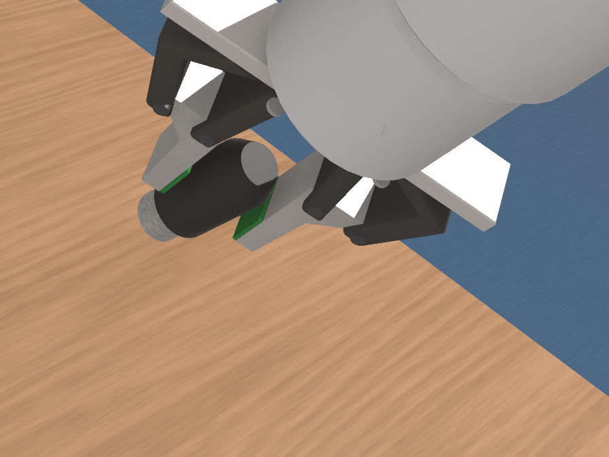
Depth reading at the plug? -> About 51.7 centimetres.
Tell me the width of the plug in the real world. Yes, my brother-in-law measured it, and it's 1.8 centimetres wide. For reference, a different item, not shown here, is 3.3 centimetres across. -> 1.8 centimetres.
